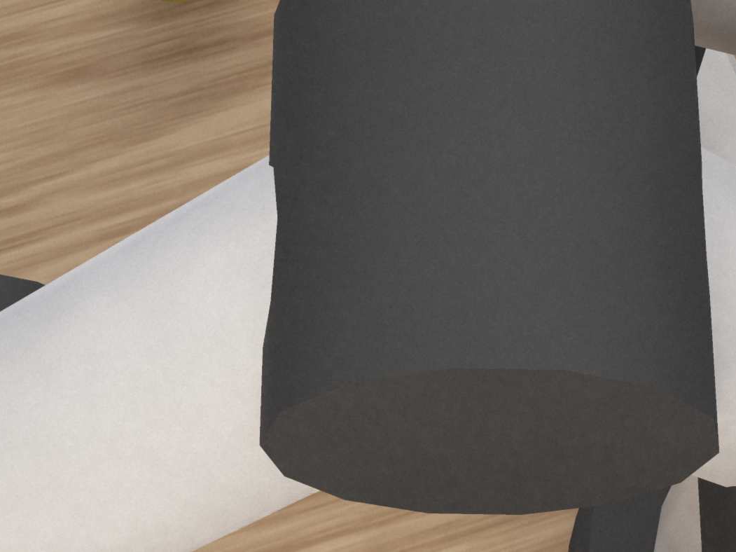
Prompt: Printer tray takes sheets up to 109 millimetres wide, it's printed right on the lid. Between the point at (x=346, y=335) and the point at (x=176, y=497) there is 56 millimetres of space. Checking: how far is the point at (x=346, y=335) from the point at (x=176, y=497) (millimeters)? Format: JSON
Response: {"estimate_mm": 56}

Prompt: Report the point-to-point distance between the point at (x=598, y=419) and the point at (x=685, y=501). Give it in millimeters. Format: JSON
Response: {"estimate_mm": 149}

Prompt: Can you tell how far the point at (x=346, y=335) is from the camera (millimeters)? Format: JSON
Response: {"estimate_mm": 264}

